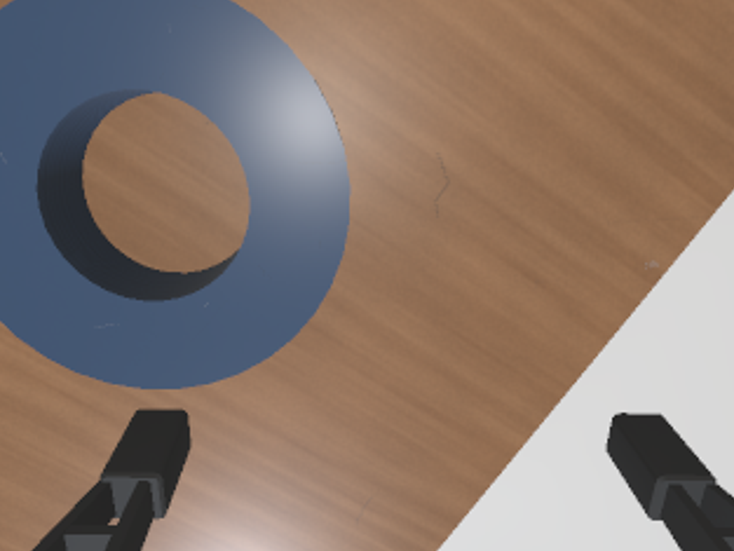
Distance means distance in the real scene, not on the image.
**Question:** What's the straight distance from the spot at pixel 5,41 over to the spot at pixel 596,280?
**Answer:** 10.6 cm

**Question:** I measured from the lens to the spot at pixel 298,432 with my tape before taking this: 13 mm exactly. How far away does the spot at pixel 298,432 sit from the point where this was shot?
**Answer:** I think there's been a mix-up: it looks like 13.2 cm, not 13 mm.

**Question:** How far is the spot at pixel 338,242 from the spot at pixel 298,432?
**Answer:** 4.8 cm

